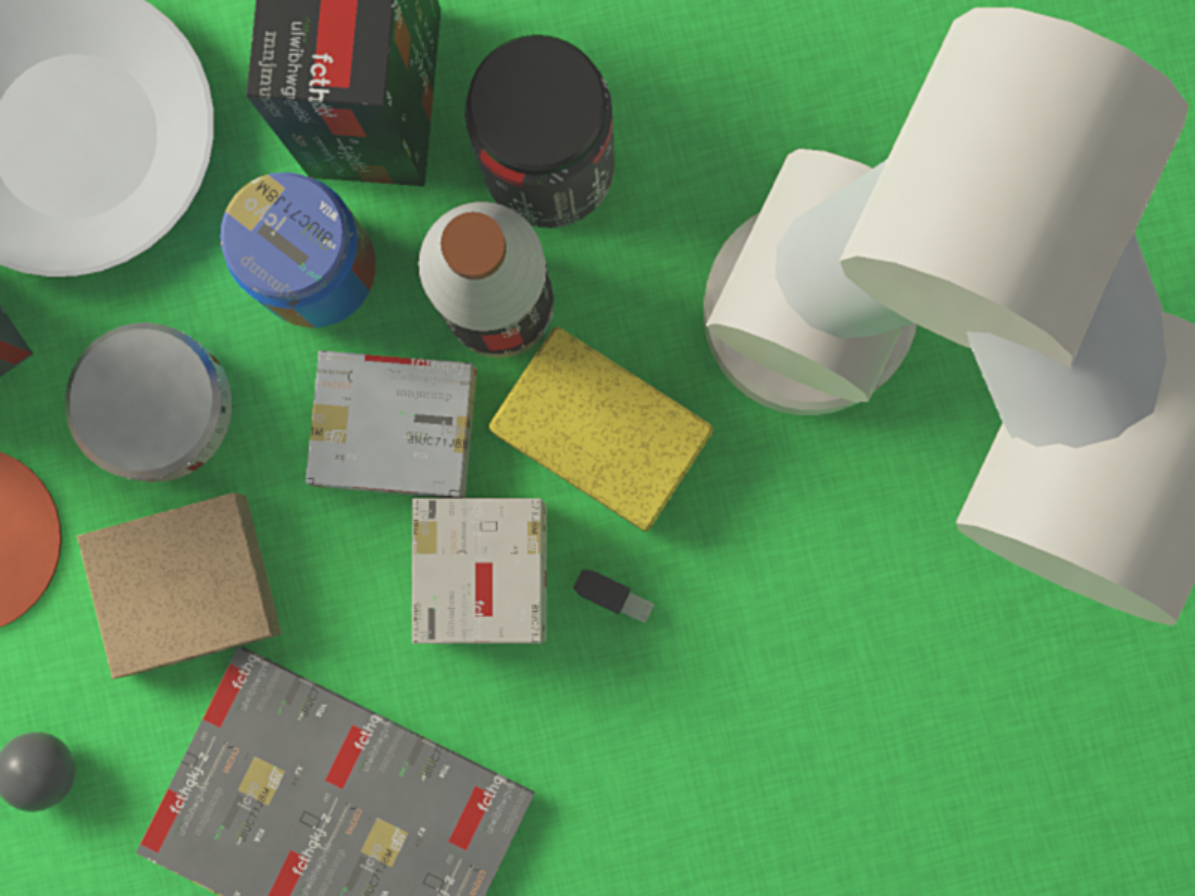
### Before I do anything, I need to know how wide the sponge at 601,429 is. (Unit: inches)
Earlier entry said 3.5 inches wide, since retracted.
2.6 inches wide.

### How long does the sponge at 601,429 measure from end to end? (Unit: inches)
I'd put the sponge at 601,429 at 4 inches.

